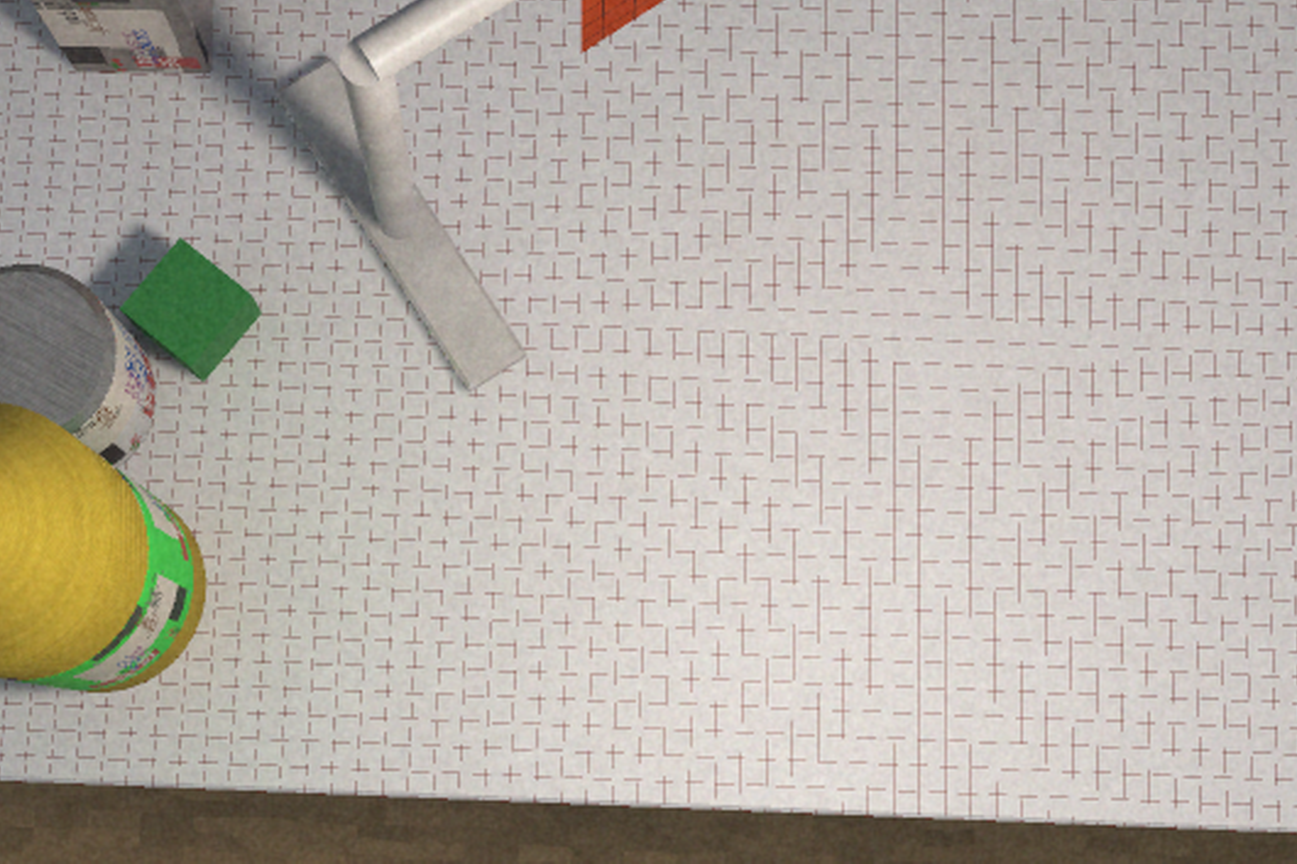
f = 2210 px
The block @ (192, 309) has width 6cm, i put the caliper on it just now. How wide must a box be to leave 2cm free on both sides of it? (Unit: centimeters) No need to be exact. 10cm.
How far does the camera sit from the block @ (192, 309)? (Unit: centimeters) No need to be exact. Around 121cm.
